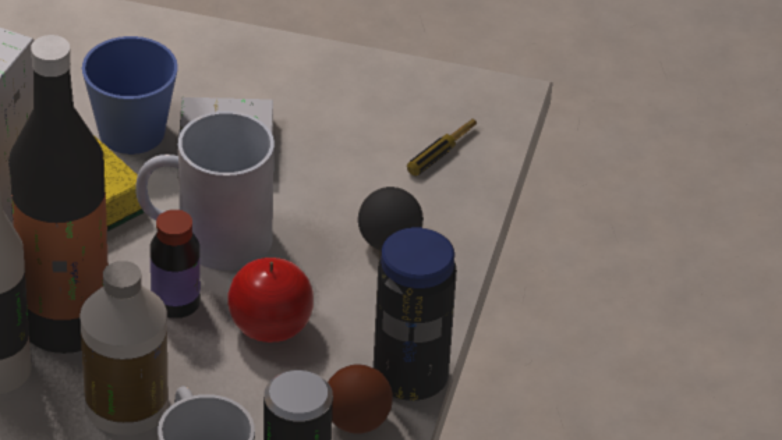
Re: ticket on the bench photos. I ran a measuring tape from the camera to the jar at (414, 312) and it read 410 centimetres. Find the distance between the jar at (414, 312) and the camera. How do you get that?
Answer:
Depth ≈ 410.0 cm (given)
So the depth is 410.0 cm.
